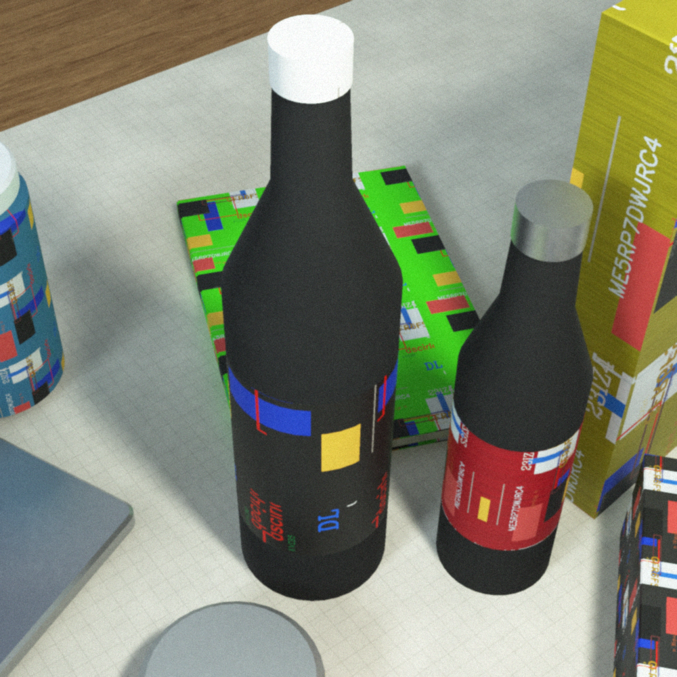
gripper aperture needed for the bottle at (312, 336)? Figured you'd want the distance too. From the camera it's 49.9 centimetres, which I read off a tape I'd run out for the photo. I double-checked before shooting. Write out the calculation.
Distance = 49.9 cm (given)
Opposite edges: (222, 302), (400, 313)
Apparent size = sqrt((400 - 222)^2 + (313 - 302)^2) = 178 px
Focal length ≈ 1220 px
True size = distance * apparent size / focal length = 49.9 * 178 / 1220 = 7.3 cm
